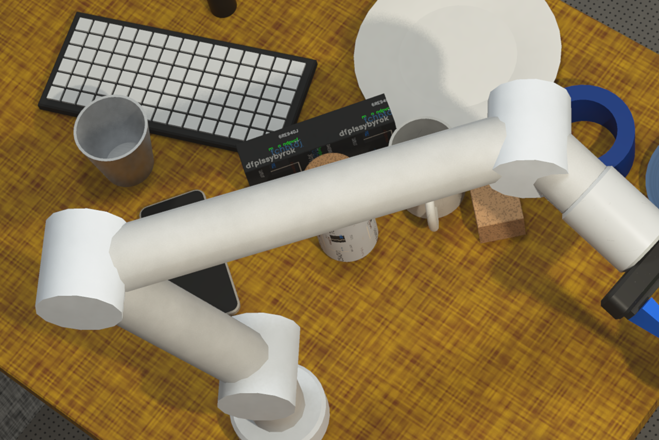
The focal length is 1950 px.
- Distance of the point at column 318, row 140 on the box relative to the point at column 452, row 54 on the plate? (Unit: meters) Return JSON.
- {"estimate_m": 0.22}
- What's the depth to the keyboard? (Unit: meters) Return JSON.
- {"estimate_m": 2.24}
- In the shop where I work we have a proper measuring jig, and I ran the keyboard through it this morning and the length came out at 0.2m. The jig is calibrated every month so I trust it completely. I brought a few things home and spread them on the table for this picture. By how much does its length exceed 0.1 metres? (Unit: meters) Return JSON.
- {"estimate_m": 0.1}
